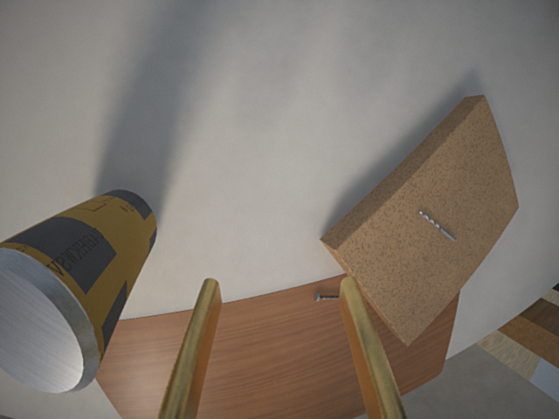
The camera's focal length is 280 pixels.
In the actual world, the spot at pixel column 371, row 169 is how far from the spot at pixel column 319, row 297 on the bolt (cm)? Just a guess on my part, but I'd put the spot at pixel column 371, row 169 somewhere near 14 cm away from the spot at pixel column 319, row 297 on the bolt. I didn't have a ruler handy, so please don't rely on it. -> Around 11.2 cm.
